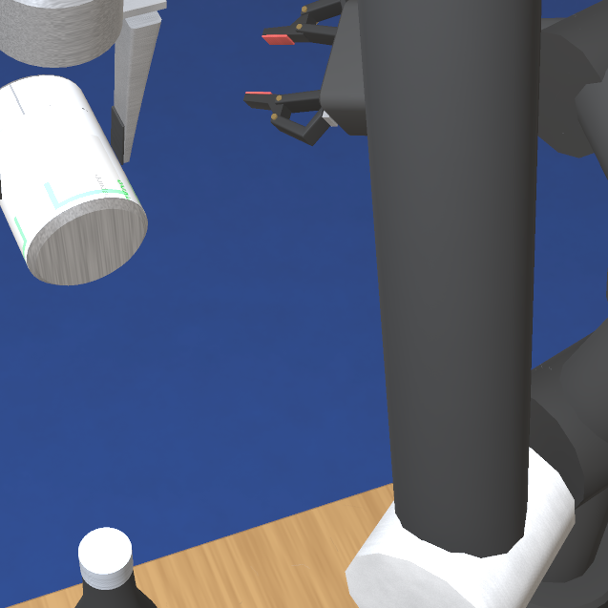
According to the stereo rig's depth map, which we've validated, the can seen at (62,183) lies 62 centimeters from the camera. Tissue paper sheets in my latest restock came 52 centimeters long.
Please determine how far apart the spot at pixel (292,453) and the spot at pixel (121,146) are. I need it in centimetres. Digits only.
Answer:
96.5
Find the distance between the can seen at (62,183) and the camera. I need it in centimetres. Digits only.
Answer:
62
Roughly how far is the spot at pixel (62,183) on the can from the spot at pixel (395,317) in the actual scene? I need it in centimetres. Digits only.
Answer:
17.1
